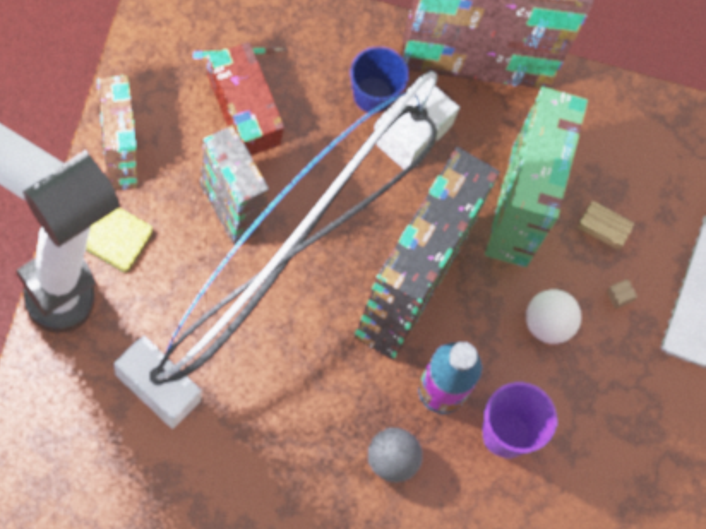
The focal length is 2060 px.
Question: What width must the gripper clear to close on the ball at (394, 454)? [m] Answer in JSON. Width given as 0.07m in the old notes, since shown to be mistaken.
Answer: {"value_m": 0.06}

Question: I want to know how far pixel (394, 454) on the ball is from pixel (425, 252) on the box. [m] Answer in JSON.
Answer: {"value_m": 0.29}

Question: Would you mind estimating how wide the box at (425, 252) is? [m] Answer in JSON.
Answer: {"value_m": 0.06}

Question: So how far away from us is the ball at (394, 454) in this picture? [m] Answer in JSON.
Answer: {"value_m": 2.49}

